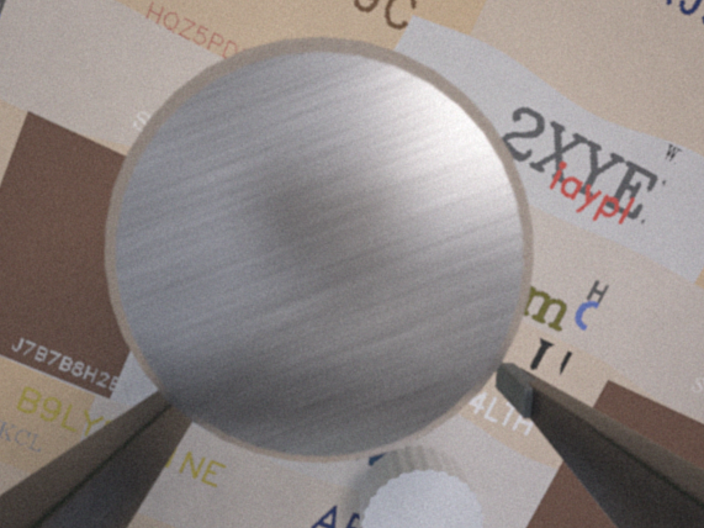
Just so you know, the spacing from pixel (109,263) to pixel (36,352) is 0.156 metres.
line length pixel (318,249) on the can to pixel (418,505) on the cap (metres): 0.161
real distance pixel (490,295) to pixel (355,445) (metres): 0.035
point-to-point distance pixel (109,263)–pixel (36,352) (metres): 0.156
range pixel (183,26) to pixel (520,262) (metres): 0.169
